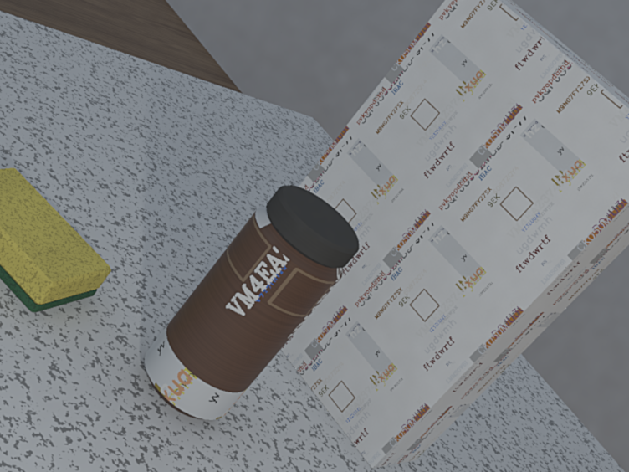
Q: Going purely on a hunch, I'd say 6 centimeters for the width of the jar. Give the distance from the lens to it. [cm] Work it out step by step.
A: Physical span: about 5.9 cm
Edges: (209, 271), (289, 338)
Apparent span = sqrt((289 - 209)^2 + (338 - 271)^2) = 104 px
Focal length: about 1040 px
Distance = focal length * physical span / apparent span = 1040 * 5.9 / 104 = 59.0 cm
